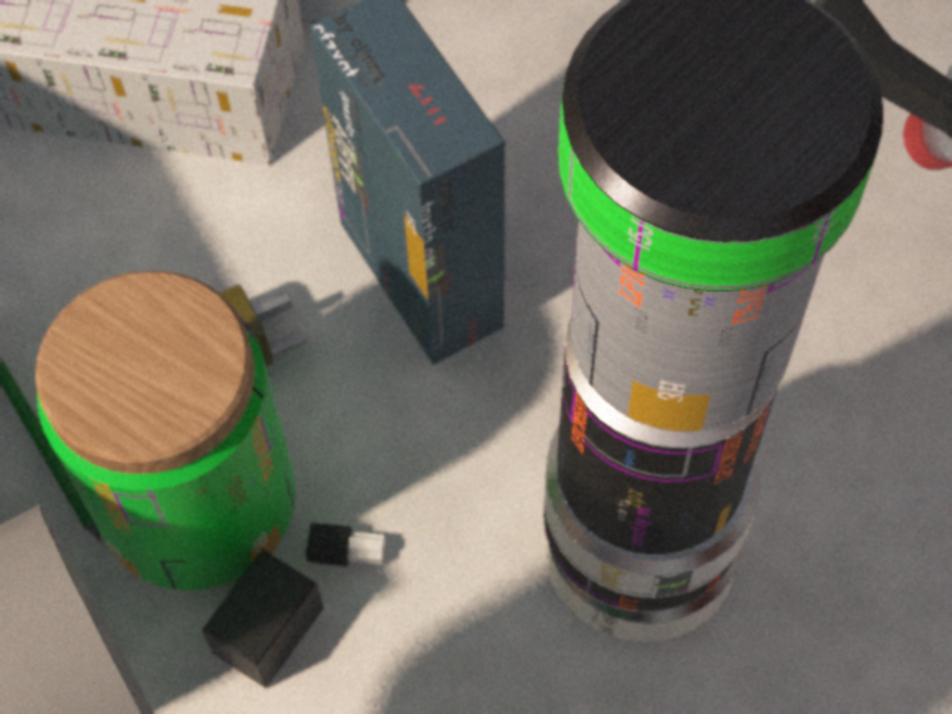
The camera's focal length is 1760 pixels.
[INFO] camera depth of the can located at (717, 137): 0.456 m
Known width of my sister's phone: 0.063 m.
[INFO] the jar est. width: 0.085 m
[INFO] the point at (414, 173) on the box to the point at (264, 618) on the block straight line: 0.199 m
